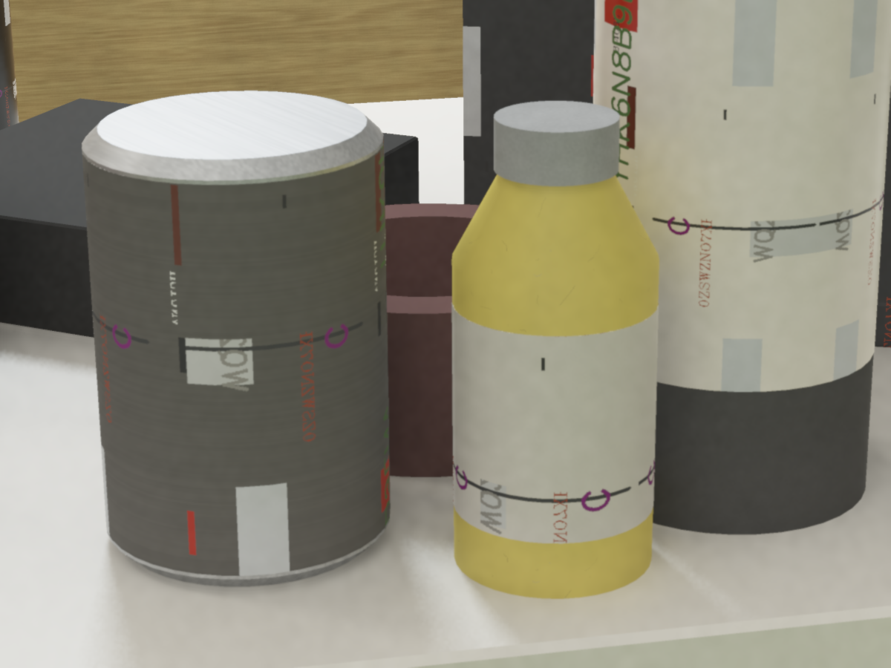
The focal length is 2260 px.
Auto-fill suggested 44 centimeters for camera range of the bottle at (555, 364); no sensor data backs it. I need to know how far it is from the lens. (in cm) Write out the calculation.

True span ≈ 5.0 cm
Edge pixels: (452, 349), (657, 349)
Span in the image = 657 − 452 = 205 px
Distance from the camera = focal length × true span / span in the image = 2260 × 5.0 / 205 = 55.1 cm
